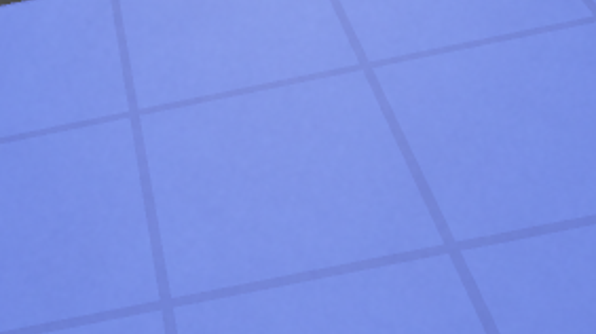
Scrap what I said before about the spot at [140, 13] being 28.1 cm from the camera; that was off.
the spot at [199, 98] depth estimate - 20.1 cm
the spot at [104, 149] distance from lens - 19 cm
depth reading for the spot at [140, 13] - 22.6 cm
